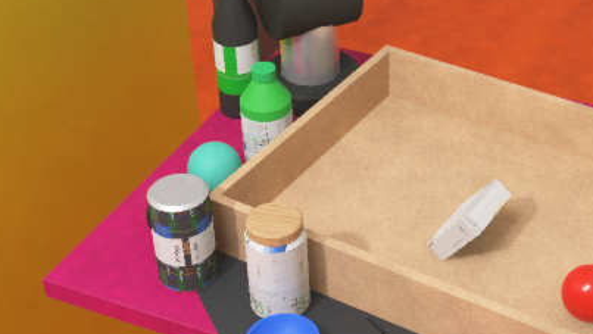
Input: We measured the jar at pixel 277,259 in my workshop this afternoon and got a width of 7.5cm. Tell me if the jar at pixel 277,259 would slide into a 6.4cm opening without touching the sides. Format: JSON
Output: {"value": false}
